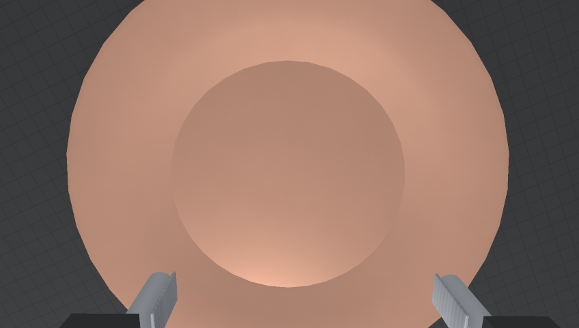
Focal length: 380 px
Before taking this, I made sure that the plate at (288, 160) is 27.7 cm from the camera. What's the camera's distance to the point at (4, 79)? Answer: 26.9 cm
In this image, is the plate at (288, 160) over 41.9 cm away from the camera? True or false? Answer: false
